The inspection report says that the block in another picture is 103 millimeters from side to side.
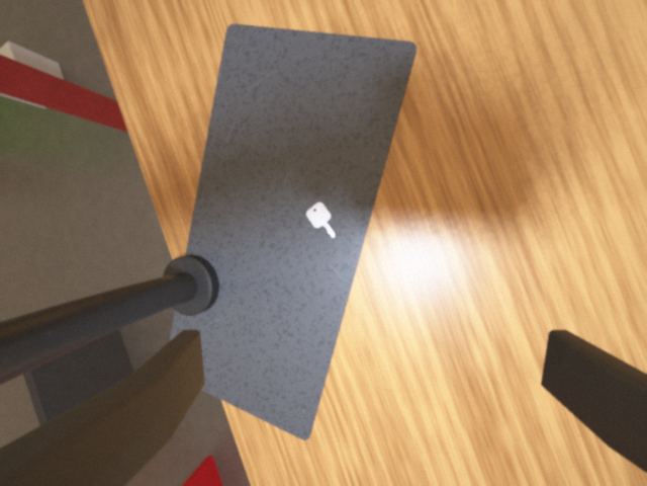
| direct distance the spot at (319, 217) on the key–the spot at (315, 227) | 14 millimeters. |
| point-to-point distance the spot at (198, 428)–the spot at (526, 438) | 1667 millimeters. |
